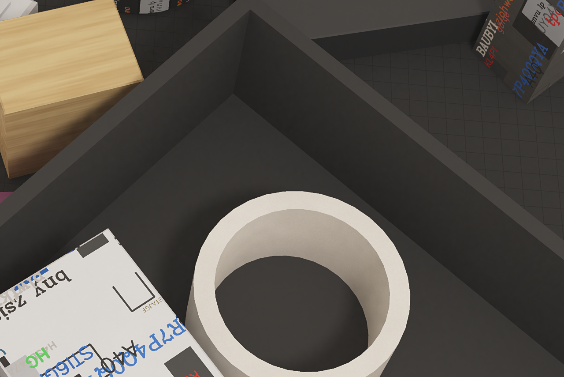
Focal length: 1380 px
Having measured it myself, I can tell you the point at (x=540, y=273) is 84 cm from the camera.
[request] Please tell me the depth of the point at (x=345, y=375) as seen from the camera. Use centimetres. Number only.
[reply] 79.6
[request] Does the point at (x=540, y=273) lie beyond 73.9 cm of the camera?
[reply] Yes
